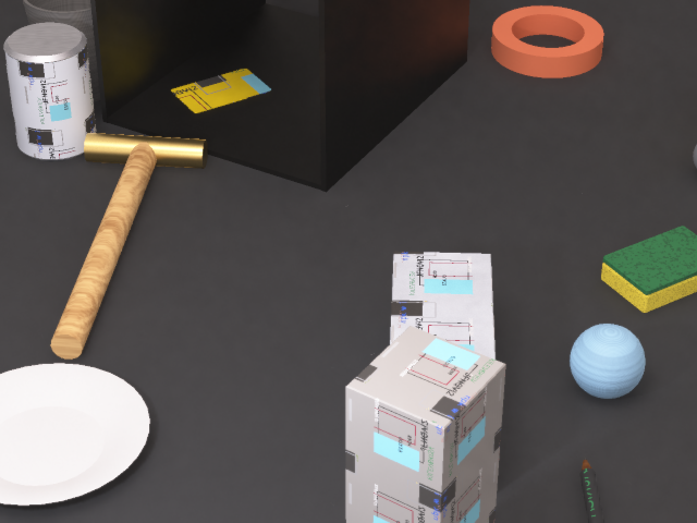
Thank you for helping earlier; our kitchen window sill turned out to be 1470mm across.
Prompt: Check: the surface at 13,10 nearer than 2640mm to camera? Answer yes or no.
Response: yes

